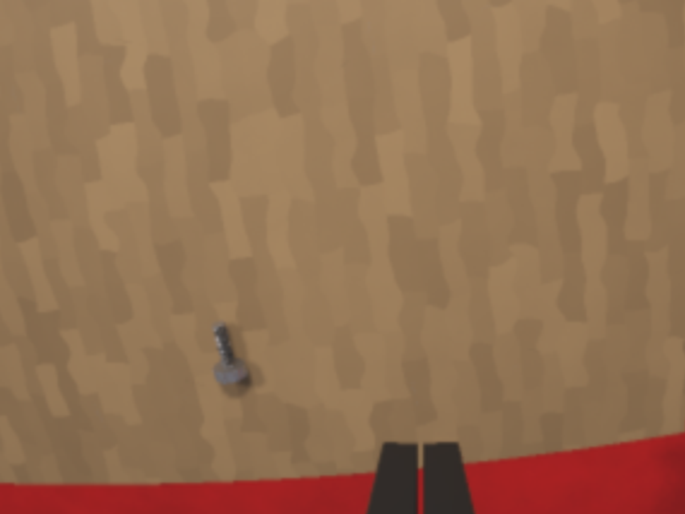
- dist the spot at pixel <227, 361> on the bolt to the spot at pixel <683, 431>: 216mm.
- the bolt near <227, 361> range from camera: 300mm.
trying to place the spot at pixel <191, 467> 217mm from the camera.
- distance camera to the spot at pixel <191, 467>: 333mm.
